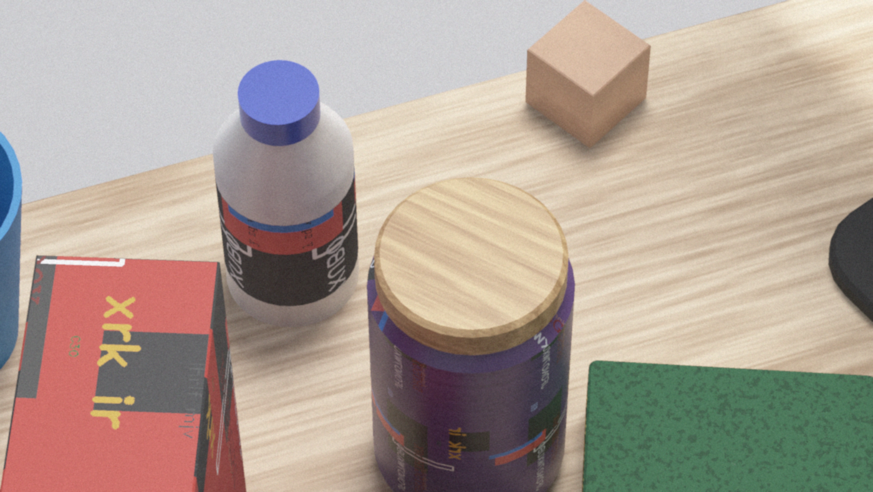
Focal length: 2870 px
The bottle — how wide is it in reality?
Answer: approx. 2 inches
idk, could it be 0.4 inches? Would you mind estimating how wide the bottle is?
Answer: approx. 2 inches
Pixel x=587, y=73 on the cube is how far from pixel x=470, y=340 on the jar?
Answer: approx. 8.4 inches
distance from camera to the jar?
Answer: approx. 38.3 inches
